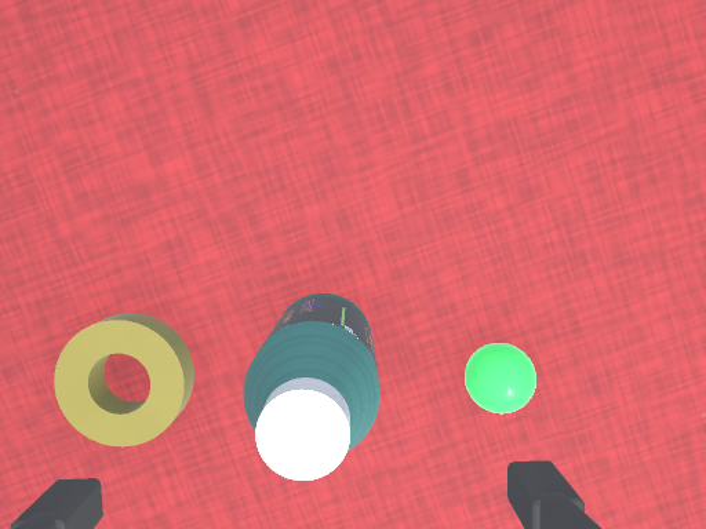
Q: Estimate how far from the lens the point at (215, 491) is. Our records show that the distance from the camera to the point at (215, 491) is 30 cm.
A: Depth: 30 cm.
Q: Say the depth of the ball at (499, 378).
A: It's 26.2 cm away.
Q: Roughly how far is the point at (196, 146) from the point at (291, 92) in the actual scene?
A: I get 5.3 cm.
